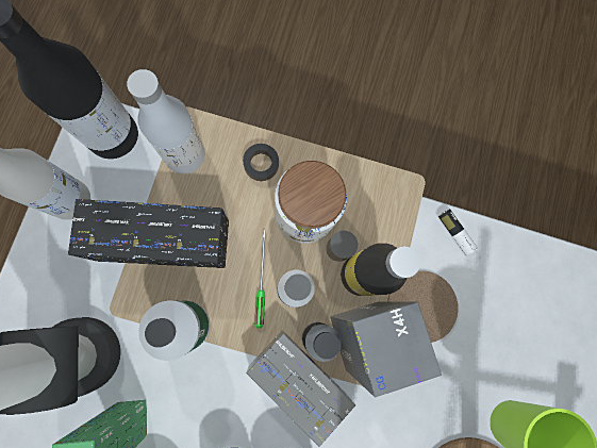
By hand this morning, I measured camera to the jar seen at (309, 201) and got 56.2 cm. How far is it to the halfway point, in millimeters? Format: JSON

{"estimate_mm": 281}

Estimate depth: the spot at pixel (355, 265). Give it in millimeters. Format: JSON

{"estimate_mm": 561}

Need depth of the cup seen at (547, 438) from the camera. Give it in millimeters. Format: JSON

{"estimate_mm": 491}

